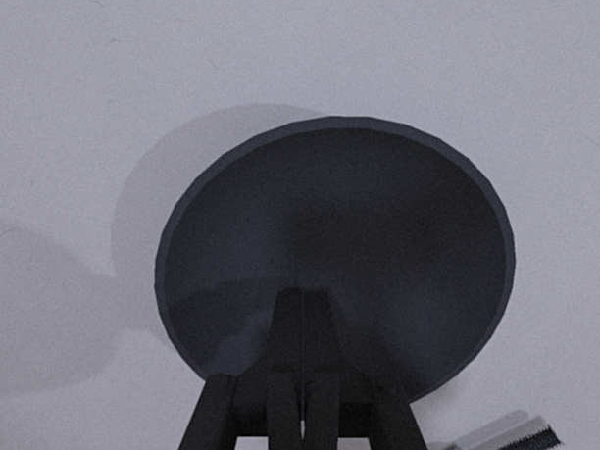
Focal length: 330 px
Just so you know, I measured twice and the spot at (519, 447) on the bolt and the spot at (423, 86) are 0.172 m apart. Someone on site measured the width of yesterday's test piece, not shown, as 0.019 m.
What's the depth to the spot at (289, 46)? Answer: 0.099 m
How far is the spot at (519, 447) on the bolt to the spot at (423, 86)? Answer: 0.172 m
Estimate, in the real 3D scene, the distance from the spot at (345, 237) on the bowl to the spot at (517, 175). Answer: 0.064 m
